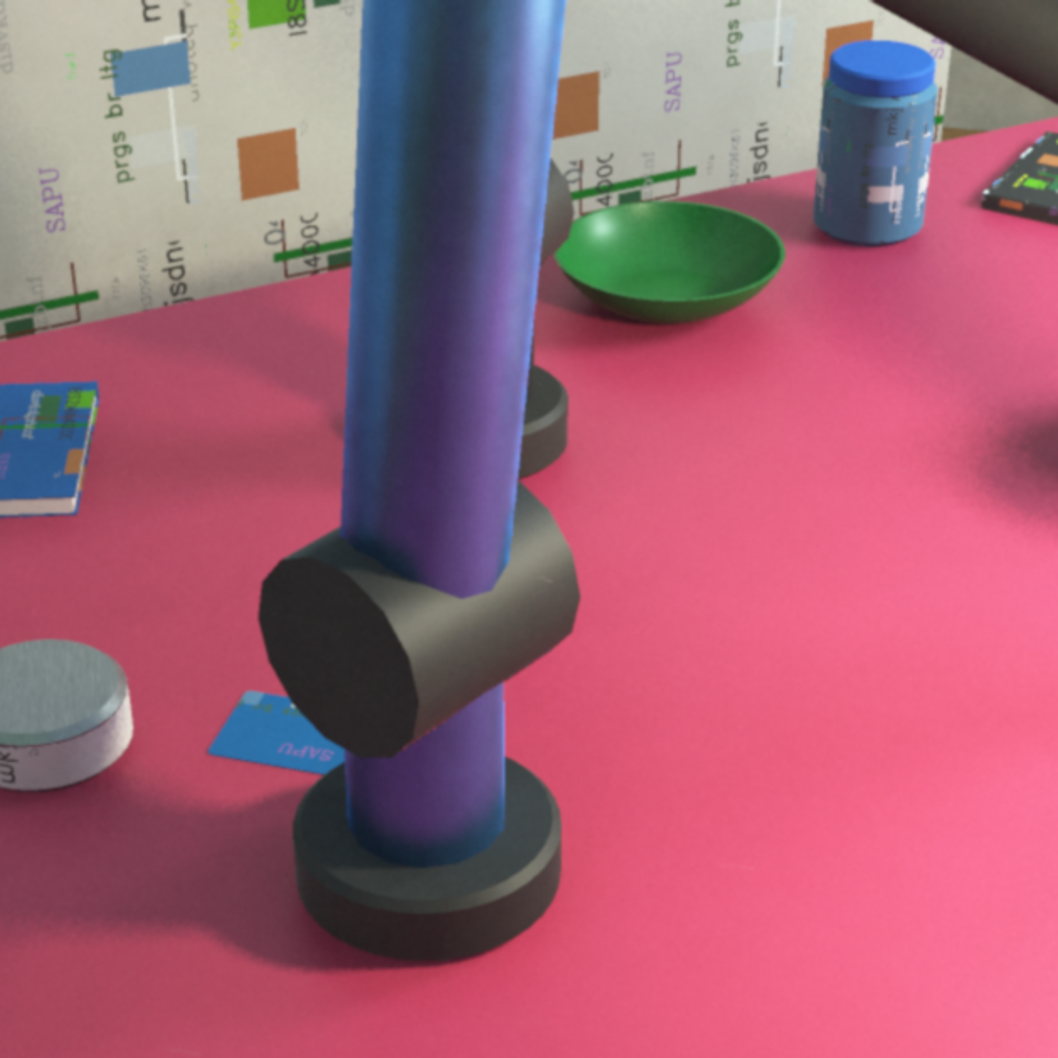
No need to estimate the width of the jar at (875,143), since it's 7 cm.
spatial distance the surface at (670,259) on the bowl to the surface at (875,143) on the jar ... 15 cm.
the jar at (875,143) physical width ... 7 cm.
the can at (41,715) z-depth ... 101 cm.
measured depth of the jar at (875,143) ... 143 cm.
